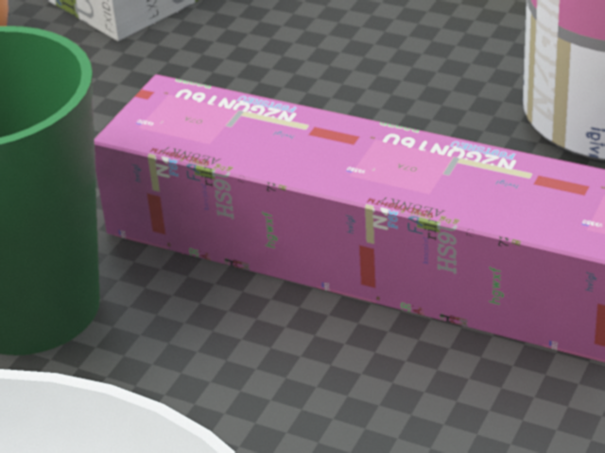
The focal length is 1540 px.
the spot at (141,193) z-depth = 21 in.
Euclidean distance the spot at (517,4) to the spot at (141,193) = 8 in.
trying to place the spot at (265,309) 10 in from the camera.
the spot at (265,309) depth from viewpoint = 20 in.
